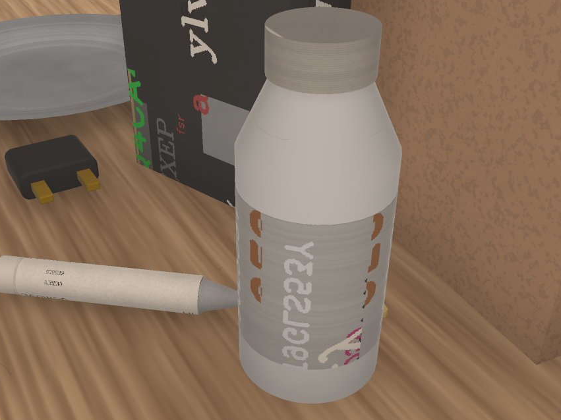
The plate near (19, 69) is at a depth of 45.6 cm.
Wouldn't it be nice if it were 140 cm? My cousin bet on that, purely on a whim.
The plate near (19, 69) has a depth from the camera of 45.6 cm.
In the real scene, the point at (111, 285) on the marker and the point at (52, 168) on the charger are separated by 9.6 cm, point to point.
